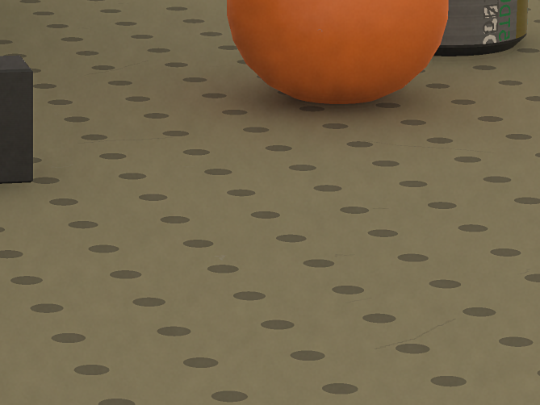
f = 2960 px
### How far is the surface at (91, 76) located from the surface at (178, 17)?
0.119 meters

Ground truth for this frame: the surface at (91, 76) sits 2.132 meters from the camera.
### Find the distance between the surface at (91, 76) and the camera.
2.132 meters

